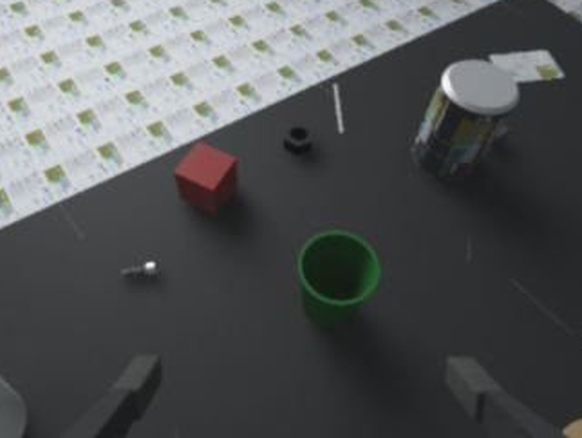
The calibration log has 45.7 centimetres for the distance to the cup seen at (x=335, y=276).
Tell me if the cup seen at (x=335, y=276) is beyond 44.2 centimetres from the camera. Yes.
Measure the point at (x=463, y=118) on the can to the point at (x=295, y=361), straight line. 29.2 centimetres.
